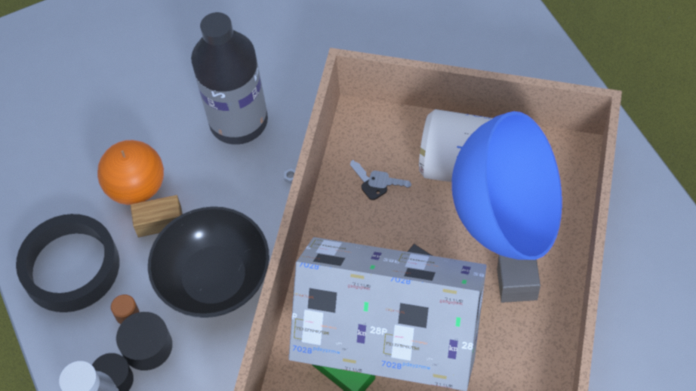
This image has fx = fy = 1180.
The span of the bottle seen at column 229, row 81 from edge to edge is 6 centimeters.
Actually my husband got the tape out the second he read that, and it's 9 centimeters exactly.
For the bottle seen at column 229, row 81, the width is 9 centimeters.
